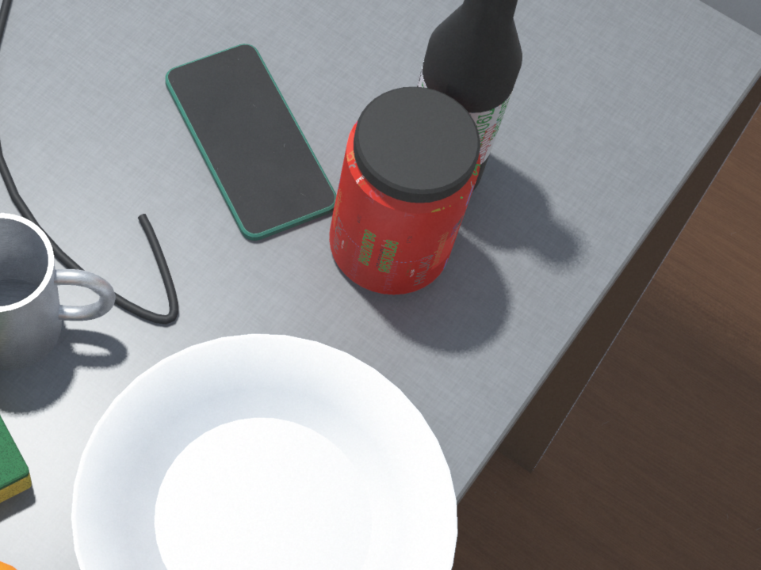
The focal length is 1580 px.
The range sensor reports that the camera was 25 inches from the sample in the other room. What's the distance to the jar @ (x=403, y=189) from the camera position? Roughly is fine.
37 inches or so.
